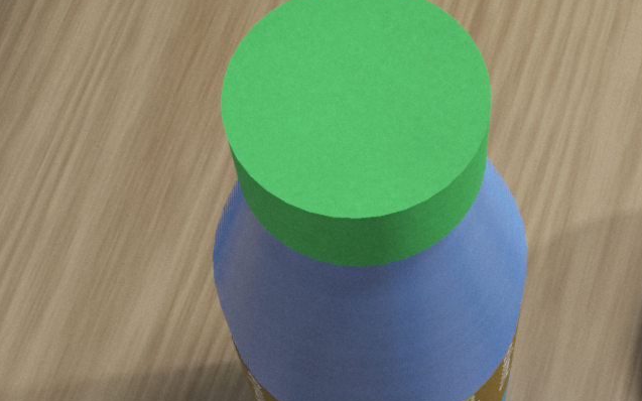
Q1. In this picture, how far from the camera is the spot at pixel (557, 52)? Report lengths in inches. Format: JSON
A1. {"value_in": 12.5}

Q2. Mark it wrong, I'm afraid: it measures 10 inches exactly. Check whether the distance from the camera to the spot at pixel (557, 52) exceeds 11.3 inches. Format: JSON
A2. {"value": false}

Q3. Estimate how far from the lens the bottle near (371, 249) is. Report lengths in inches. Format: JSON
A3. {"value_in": 4.9}

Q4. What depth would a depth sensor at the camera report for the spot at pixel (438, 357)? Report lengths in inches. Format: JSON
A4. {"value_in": 5.7}

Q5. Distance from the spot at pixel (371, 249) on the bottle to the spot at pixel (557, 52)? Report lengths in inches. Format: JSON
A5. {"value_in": 5.4}

